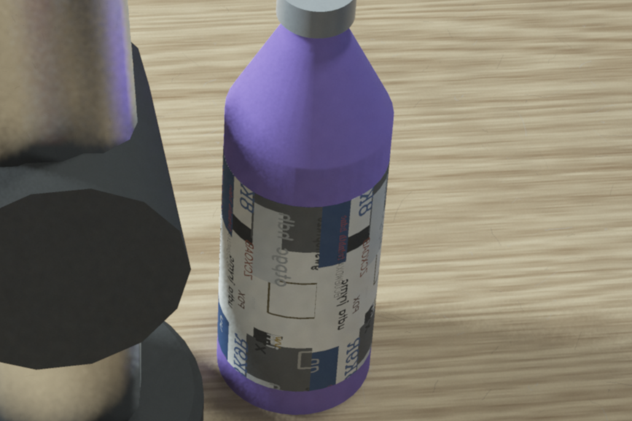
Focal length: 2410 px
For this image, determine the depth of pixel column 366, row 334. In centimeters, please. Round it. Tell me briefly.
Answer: About 101 centimeters from the camera.
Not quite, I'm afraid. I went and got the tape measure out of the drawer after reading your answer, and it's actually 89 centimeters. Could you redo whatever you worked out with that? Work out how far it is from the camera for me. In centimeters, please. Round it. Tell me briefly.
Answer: 89 centimeters, going by the figure you gave.
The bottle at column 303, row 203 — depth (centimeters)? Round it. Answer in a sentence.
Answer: The camera is 82 centimeters from the bottle at column 303, row 203.
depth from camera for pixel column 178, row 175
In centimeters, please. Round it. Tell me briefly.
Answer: 99 centimeters.
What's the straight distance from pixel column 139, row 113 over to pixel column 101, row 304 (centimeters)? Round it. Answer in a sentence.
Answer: It comes to 6 centimeters.
